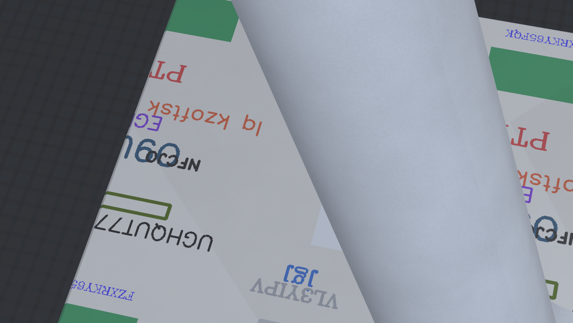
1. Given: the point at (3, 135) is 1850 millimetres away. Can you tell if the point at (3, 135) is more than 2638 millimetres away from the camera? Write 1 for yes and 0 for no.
0
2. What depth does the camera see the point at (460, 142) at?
410 millimetres
